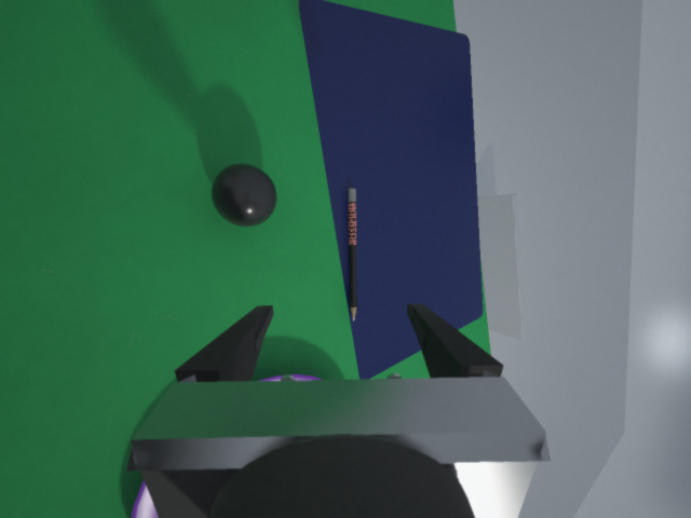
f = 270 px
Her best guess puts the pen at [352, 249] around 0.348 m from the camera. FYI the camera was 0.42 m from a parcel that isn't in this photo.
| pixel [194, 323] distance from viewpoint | 0.2 m |
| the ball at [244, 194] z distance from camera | 0.168 m |
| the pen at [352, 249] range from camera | 0.254 m |
